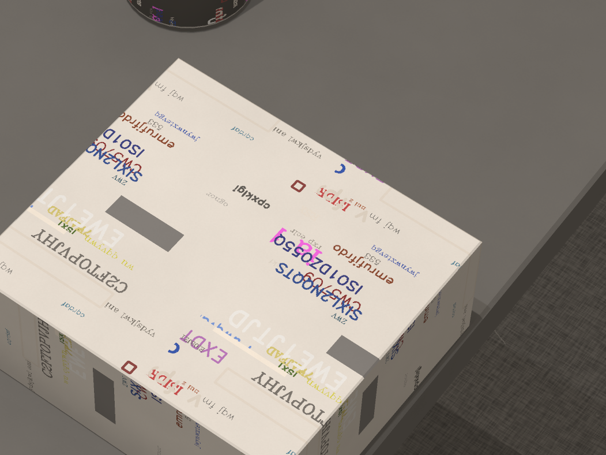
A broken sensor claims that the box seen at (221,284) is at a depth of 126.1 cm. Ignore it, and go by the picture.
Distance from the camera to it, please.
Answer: 110.7 cm
